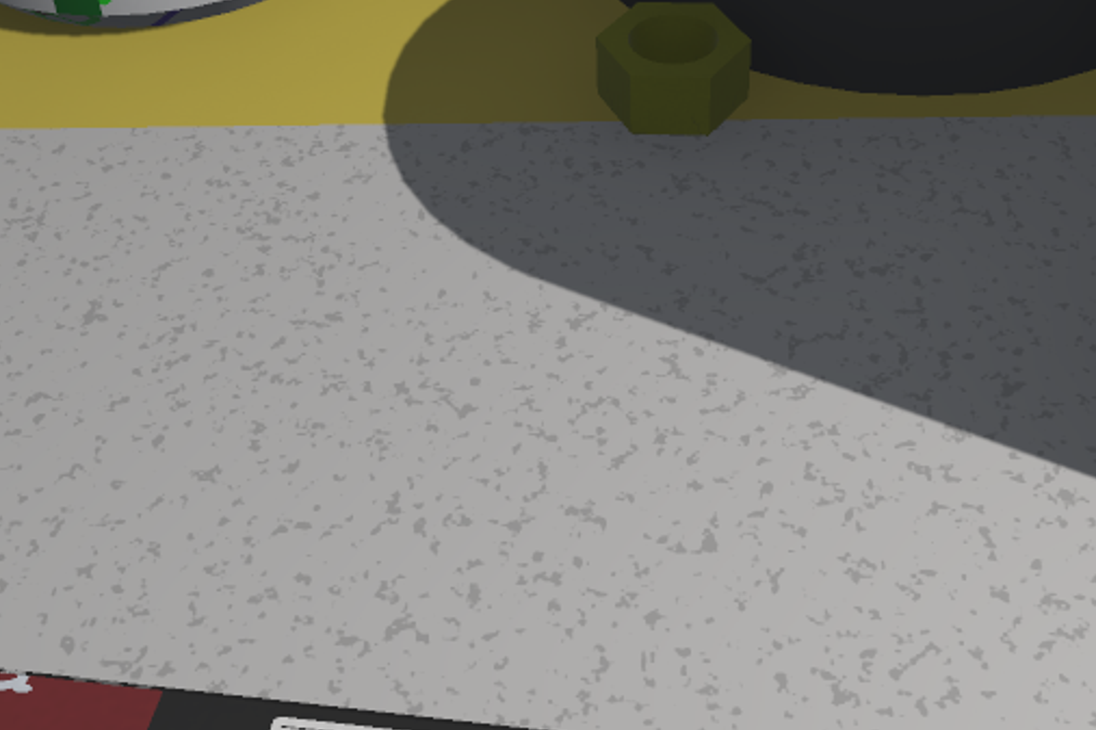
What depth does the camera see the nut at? 8.7 inches
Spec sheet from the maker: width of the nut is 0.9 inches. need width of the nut 0.9 inches
